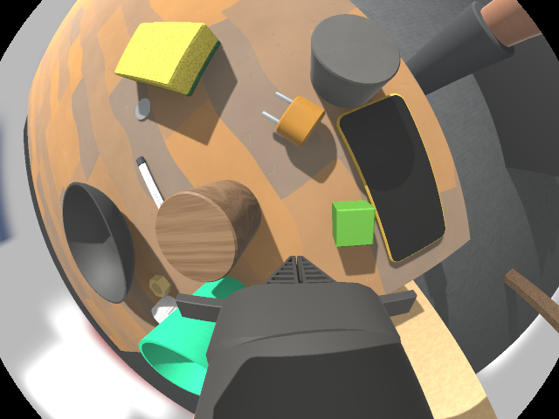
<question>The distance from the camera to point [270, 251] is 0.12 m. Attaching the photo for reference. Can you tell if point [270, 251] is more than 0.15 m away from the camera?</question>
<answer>no</answer>
